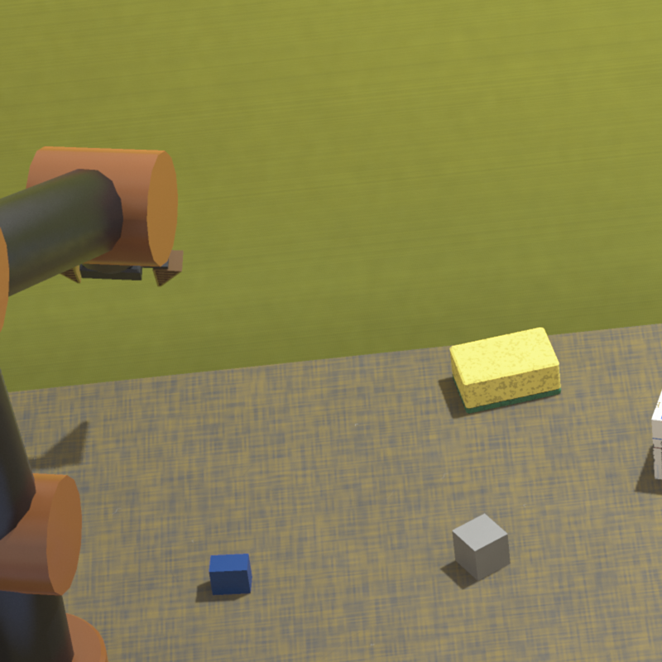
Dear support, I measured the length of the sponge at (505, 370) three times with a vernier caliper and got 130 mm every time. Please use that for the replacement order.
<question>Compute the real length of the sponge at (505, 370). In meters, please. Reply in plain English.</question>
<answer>I'll go with the given 0.13 m.</answer>
